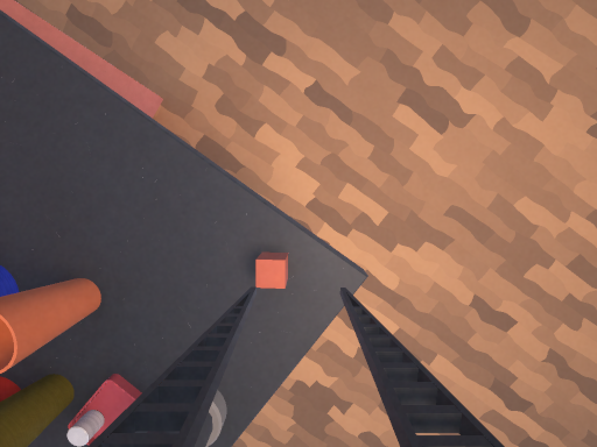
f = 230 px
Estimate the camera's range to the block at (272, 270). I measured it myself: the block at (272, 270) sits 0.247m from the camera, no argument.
0.247m

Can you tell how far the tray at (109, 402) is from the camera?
0.313m

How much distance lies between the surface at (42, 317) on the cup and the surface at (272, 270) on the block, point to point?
0.234m

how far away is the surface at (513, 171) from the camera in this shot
0.835m

